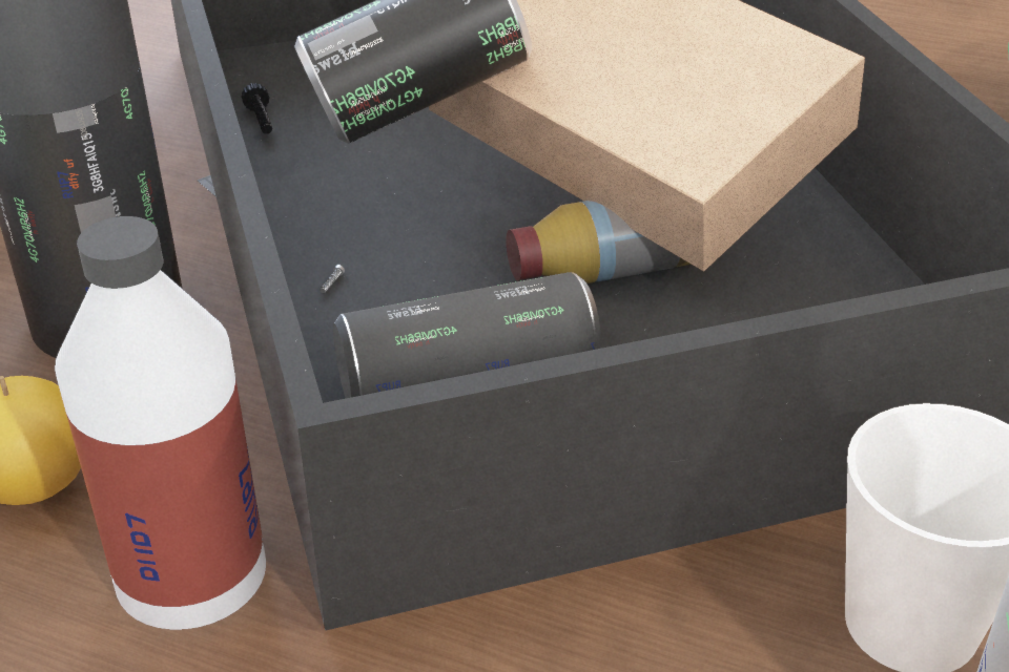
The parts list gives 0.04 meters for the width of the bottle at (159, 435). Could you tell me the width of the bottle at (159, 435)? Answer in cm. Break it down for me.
Real size = 4.0 cm (from the question)
So the width is 4.0 cm.
